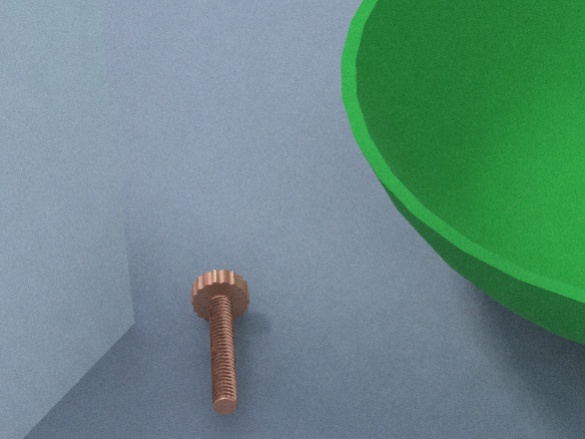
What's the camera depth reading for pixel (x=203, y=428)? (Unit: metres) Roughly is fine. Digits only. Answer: 0.44
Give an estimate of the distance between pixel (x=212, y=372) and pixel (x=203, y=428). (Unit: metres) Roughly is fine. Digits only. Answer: 0.01
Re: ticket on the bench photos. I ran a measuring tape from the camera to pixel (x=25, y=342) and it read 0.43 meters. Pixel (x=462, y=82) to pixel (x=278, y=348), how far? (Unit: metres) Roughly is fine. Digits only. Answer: 0.08
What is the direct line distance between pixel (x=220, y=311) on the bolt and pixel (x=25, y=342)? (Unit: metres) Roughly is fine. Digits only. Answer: 0.05
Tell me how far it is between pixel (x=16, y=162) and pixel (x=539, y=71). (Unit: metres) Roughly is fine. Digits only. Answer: 0.15
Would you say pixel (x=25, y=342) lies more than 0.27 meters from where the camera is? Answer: yes
